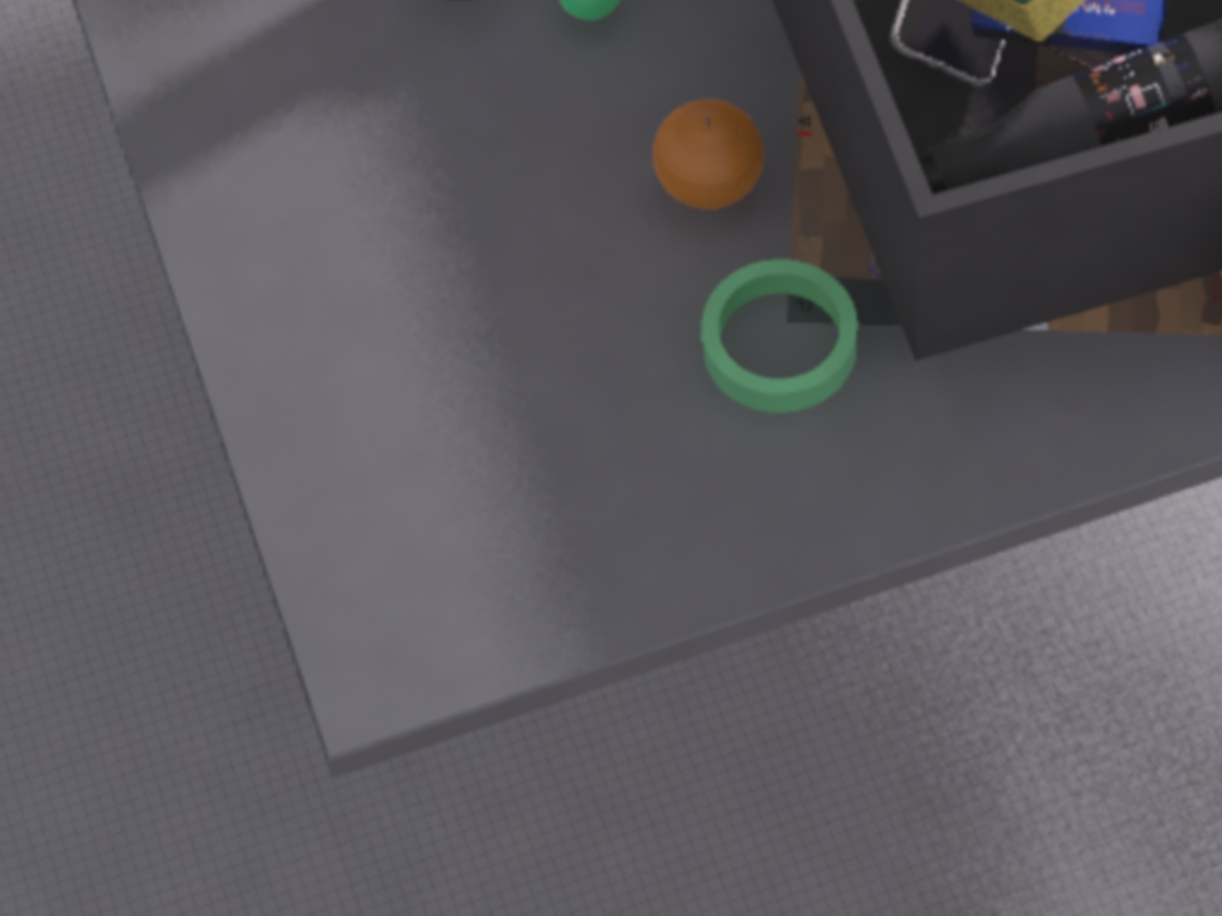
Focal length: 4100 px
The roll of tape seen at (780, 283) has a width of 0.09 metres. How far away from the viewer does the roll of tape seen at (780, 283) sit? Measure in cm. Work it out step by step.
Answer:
Real size ≈ 9.0 cm, as given
Edge pixels: (704, 337), (854, 337)
Size in the image = 854 - 704 = 150 px
Distance = focal length · real size / size in the image = 4100 · 9.0 / 150 = 246.0 cm
